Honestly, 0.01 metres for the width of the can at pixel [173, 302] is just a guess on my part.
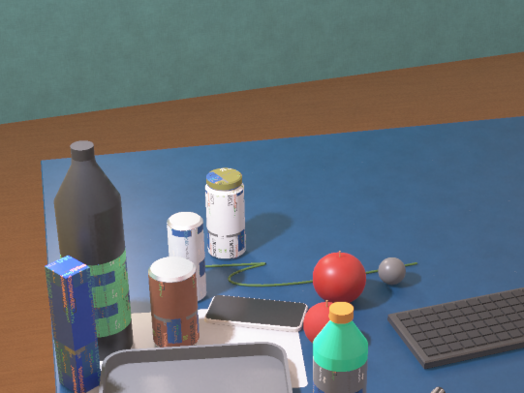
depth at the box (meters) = 1.48
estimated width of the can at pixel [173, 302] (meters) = 0.06
